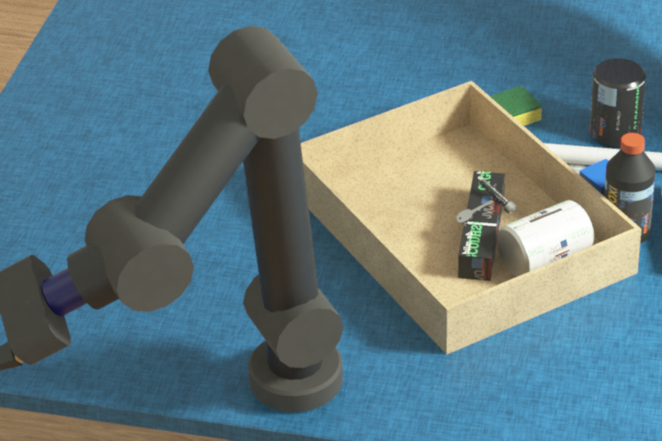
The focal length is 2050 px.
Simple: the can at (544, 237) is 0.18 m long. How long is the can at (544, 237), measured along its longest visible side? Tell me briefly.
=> It's 0.18 m long.
